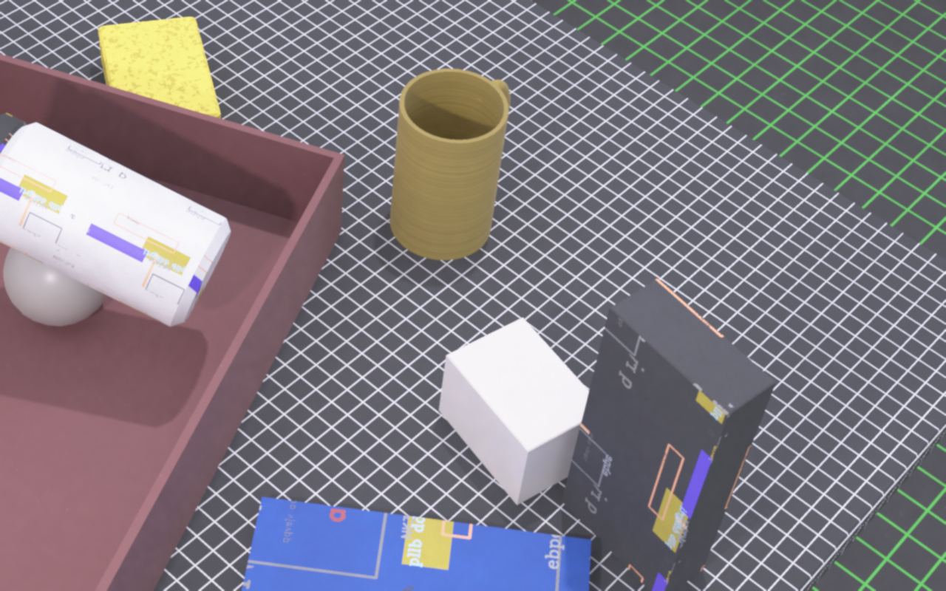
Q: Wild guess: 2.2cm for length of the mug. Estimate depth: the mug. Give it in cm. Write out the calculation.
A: True size ≈ 13.1 cm
Edges: (430, 258), (459, 69)
Apparent size = √((459 - 430)² + (258 - 69)²) = 191 px
Focal length ≈ 1590 px
Depth = focal length × true size / apparent size = 1590 × 13.1 / 191 = 109.1 cm
